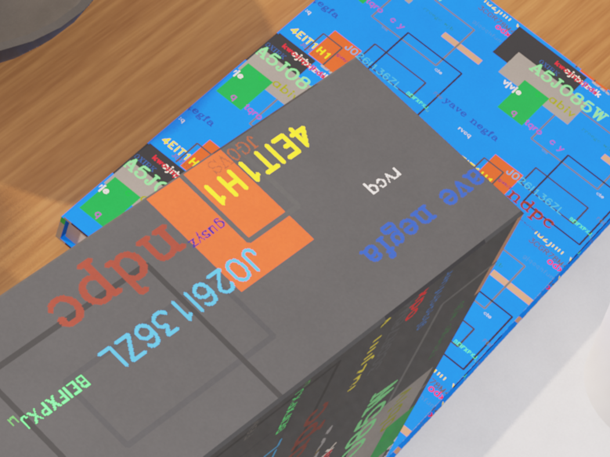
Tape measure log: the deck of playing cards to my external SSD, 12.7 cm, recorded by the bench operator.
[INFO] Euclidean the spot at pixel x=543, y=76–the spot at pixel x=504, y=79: 1.6 cm
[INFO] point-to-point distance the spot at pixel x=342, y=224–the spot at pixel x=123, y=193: 24.6 cm
